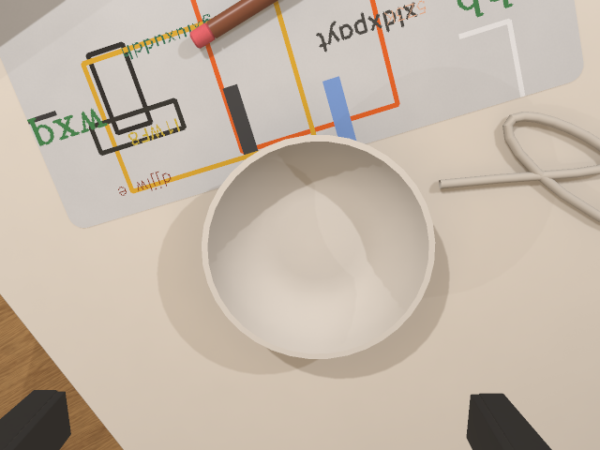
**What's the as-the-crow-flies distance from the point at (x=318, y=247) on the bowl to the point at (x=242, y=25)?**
about 4.7 inches

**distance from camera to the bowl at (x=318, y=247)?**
about 9.6 inches

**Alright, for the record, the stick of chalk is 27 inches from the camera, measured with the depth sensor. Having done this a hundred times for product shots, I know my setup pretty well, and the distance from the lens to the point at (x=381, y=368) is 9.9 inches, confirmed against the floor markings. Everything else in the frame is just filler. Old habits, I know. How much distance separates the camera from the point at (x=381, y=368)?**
9.9 inches

